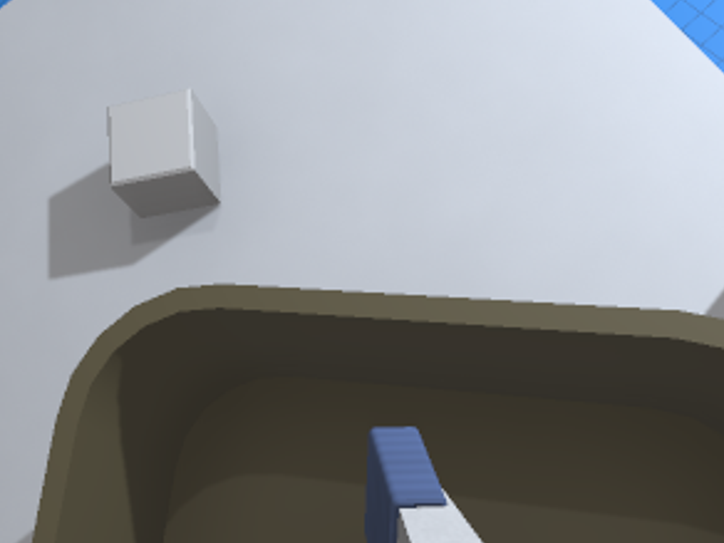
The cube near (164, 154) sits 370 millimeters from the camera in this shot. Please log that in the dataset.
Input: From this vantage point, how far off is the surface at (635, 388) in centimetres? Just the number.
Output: 31.8
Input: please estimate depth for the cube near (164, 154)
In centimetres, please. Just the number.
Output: 37
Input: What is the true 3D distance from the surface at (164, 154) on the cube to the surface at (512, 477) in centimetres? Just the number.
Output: 16.3
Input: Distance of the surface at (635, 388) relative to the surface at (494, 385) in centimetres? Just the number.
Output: 4.3
